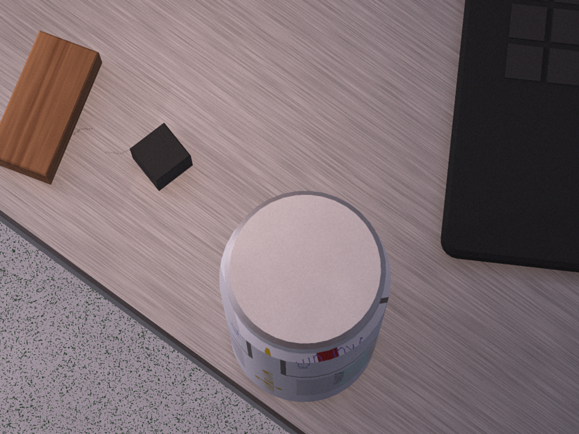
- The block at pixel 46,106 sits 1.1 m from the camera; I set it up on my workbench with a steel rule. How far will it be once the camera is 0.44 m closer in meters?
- 0.66 m.
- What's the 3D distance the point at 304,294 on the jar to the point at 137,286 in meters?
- 0.211 m.
